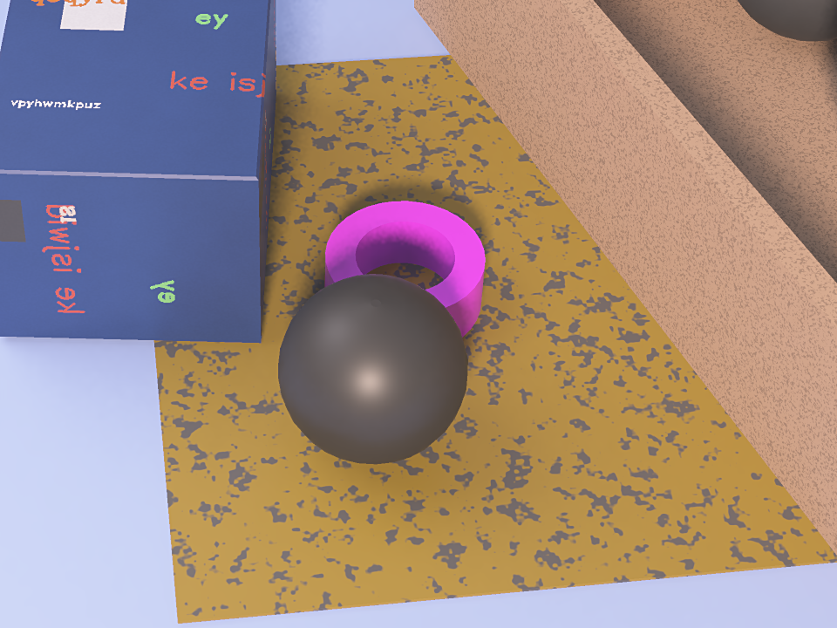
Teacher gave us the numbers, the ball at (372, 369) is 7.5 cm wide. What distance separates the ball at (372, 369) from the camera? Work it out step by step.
Actual size ~ 7.5 cm (given)
Edge pixels: (278, 368), (467, 368)
Size in pixels = 467 - 278 = 189 px
Focal length ~ 2180 px
Depth = focal length * actual size / size in pixels = 2180 * 7.5 / 189 = 86.5 cm
